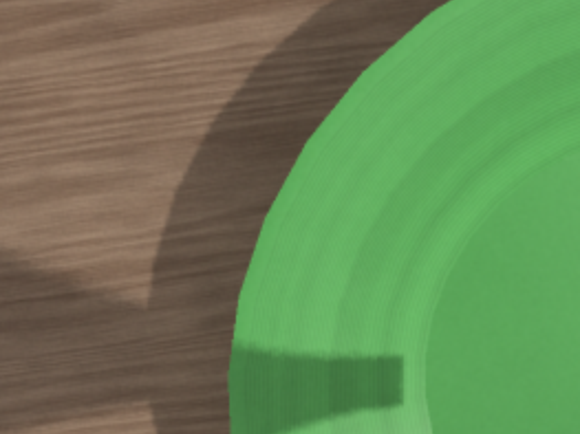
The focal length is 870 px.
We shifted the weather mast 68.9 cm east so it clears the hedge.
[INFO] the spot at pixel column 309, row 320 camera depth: 17.4 cm
